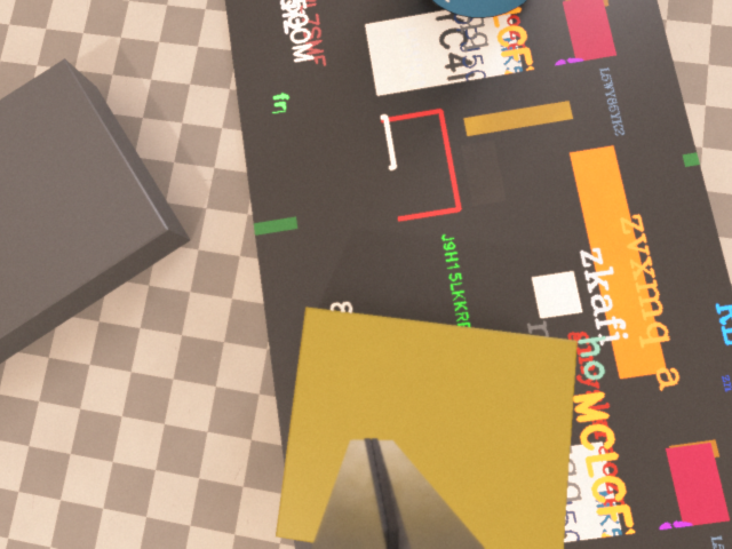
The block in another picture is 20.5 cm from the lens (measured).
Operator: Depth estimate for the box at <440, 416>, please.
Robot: The range from the camera to the box at <440, 416> is 17.7 cm.
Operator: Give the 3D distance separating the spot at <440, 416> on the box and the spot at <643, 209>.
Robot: From the spot at <440, 416> on the box to the spot at <643, 209> it is 15.7 cm.
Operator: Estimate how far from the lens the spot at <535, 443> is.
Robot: The depth of the spot at <535, 443> is 17.7 cm.
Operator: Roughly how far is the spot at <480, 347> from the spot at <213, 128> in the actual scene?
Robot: The Euclidean distance from the spot at <480, 347> to the spot at <213, 128> measures 18.5 cm.
